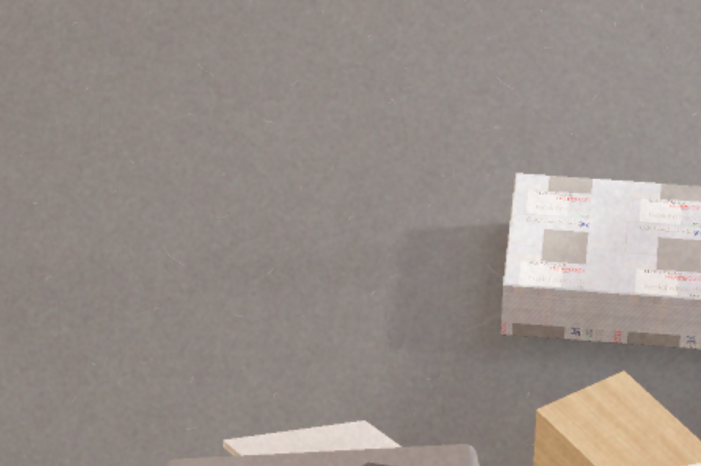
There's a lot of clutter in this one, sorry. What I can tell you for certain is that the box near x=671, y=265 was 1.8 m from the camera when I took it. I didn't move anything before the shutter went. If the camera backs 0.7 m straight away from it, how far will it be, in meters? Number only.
2.5
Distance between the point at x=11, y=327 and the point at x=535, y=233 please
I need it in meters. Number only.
0.3
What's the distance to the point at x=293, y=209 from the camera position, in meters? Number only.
1.9
